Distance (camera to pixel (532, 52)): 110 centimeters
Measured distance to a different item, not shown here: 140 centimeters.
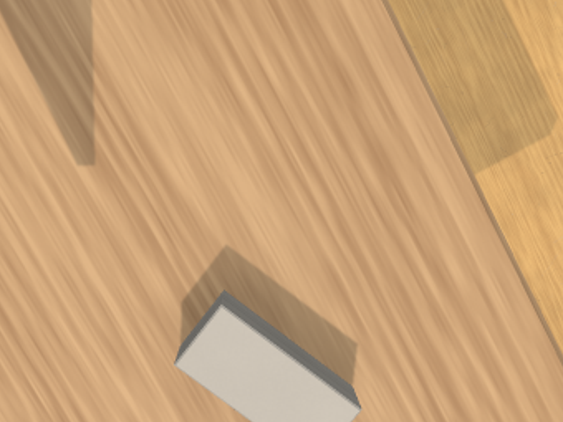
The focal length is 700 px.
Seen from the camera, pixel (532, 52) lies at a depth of 110 centimeters.
